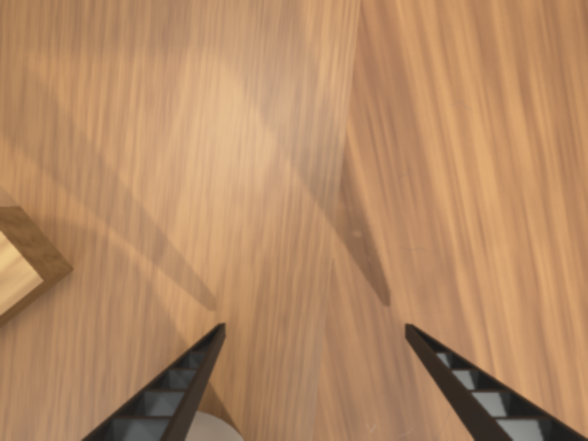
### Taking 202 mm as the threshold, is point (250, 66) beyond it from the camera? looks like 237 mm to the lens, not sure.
No.

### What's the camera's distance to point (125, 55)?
160 mm.

